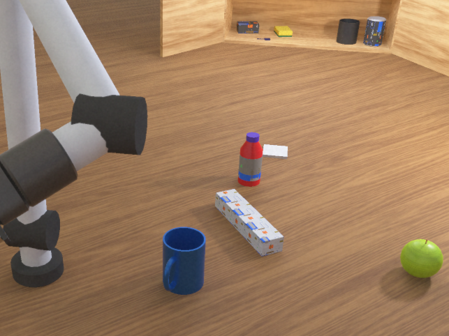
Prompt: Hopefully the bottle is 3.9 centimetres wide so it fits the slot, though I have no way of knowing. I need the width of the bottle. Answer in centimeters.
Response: About 5 cm

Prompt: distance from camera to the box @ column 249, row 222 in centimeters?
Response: About 115.7 cm

